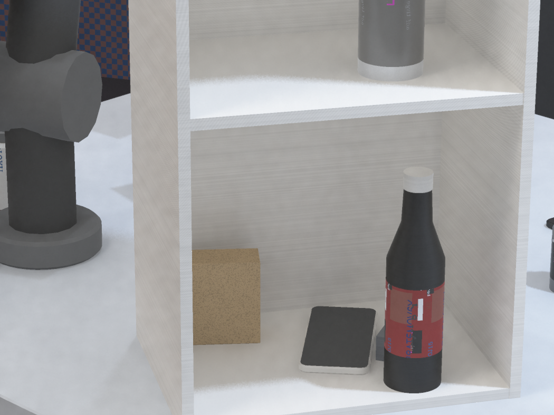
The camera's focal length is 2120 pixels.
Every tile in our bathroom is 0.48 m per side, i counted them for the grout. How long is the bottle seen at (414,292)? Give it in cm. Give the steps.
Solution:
Depth ≈ 213.6 cm
Opposite edges: (411, 393), (418, 167)
Size in pixels = √((418 − 411)² + (393 − 167)²) = 226 px
Actual size = depth × size in pixels / focal length = 213.6 × 226 / 2120 = 22.8 cm
